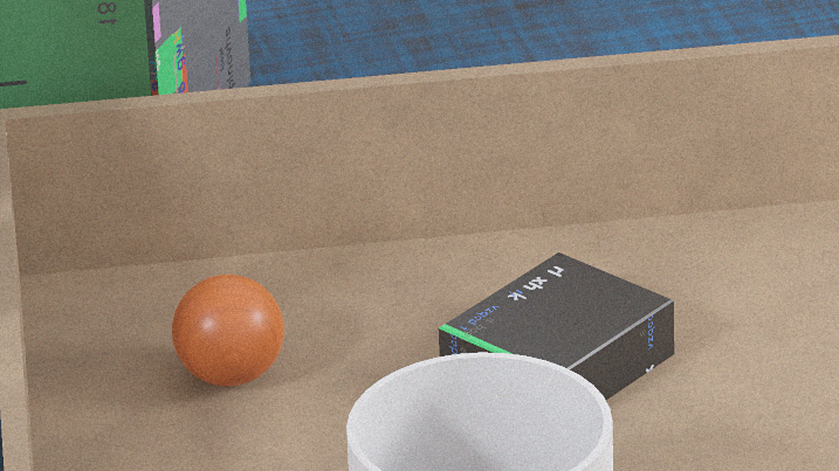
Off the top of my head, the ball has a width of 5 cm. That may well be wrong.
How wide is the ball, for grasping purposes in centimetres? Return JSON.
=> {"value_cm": 4}
